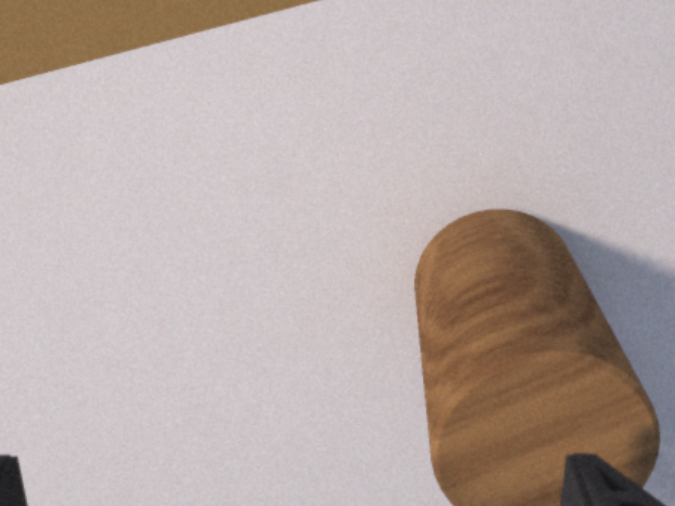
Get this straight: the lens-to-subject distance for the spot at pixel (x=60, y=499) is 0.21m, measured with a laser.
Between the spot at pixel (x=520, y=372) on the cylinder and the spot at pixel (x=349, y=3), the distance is 0.08m.
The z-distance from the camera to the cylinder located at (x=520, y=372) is 0.119m.
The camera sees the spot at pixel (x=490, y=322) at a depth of 0.13m.
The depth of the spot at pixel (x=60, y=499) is 0.21m.
